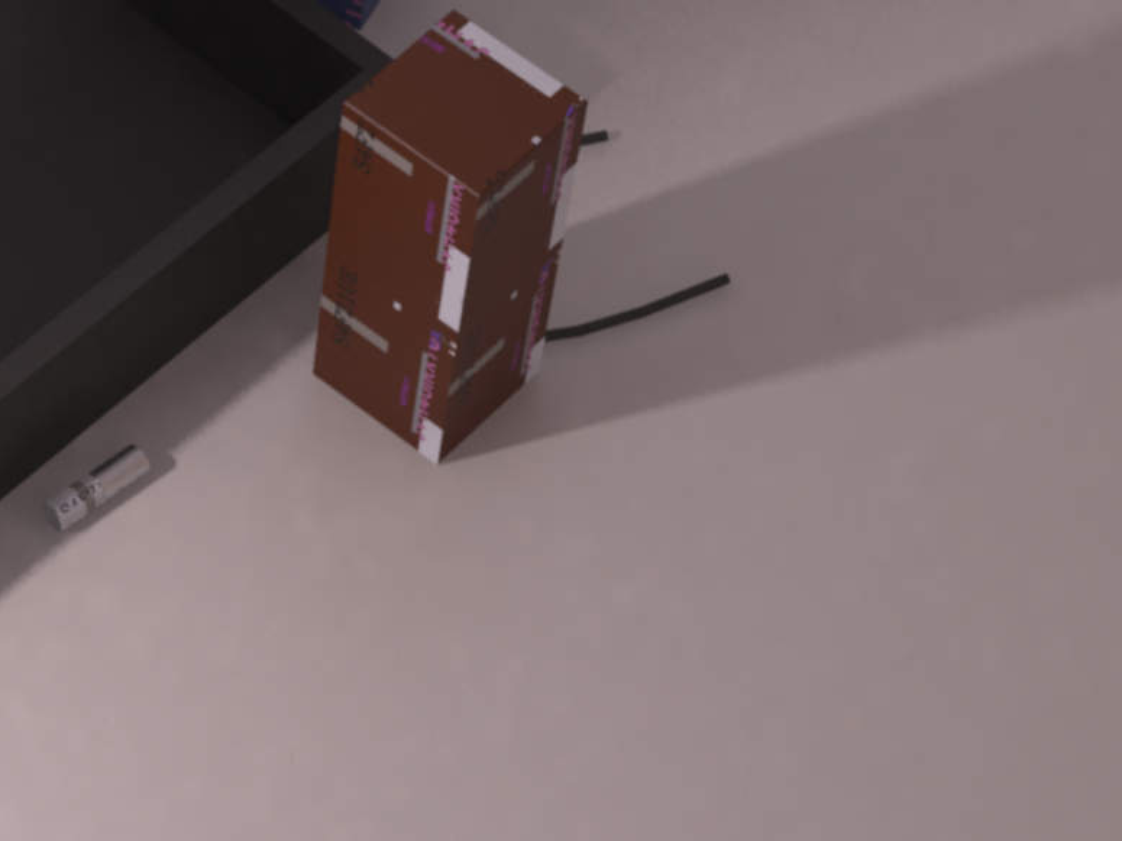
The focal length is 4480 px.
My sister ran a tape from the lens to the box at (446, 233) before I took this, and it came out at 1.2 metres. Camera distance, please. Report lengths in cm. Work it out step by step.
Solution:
Distance from the camera ≈ 120.0 cm (as stated)
No estimate is needed, so the answer is 120.0 cm.
